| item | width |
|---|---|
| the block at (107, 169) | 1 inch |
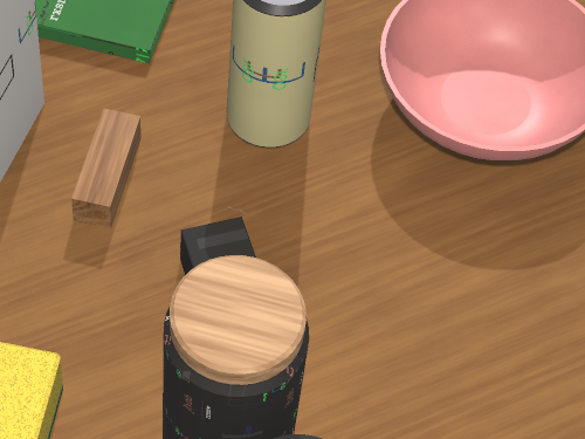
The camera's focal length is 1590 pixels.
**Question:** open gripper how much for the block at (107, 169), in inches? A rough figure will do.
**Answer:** Based on your figure, 1 inch.

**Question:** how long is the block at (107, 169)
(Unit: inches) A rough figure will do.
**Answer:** 3 inches.

